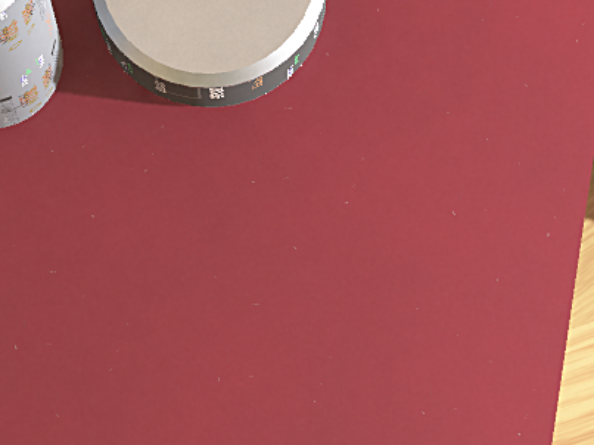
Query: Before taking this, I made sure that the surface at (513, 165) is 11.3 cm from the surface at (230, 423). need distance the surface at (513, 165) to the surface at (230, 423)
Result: 11.3 cm.
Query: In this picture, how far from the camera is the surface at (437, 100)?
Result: 87.8 cm.
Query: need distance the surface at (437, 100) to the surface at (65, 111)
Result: 11 cm.
